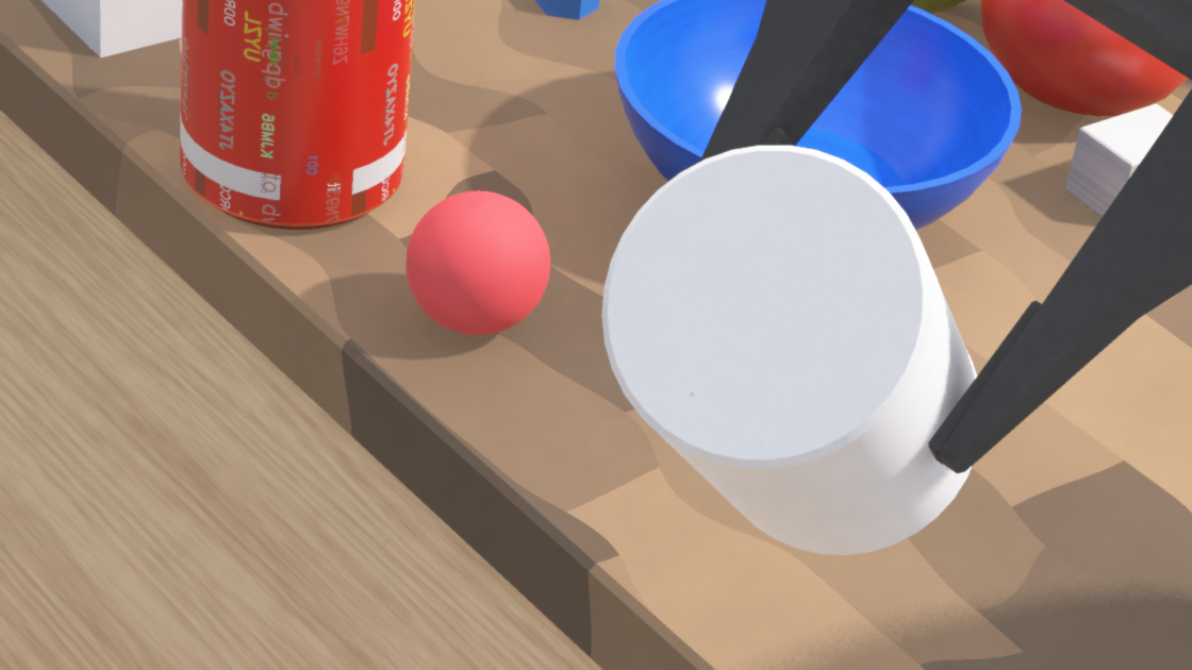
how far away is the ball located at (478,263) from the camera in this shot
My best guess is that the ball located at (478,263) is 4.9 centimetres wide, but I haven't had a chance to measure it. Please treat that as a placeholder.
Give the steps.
True size: about 3.9 cm
Edges: (406, 263), (549, 263)
Size in pixels = 549 - 406 = 143 px
Focal length: about 2640 px
Depth = focal length * true size / size in pixels = 2640 * 3.9 / 143 = 72.0 cm
